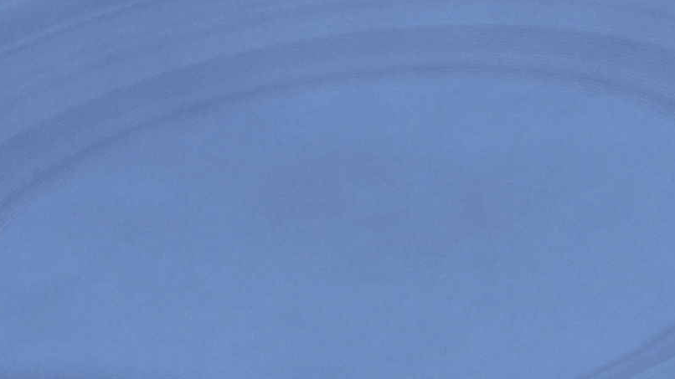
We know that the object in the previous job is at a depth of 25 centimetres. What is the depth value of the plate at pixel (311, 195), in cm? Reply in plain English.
That's 62 centimetres.

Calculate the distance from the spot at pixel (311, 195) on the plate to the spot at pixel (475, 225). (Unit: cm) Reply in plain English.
I'd say 3 centimetres.

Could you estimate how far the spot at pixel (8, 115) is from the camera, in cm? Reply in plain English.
Estimated at 66 centimetres.

